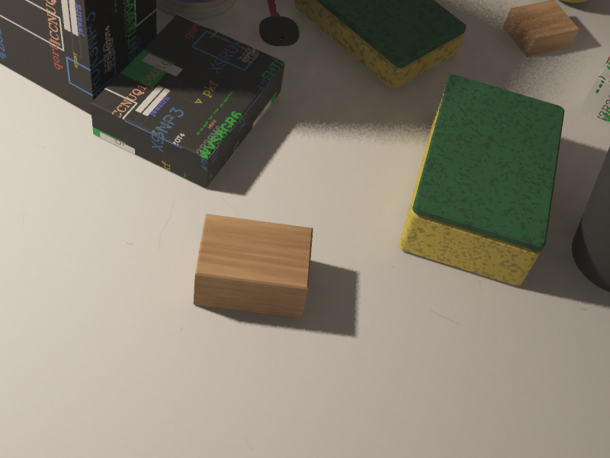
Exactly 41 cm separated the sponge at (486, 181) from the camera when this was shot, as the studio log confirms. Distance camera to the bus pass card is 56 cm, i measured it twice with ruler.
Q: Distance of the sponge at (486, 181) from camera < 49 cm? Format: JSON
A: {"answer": true}
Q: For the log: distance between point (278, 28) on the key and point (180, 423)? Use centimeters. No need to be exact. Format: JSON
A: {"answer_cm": 25}
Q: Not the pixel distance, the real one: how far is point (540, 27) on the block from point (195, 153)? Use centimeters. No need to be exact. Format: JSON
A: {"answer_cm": 23}
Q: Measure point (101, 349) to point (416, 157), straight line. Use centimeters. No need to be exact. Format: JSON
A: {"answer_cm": 19}
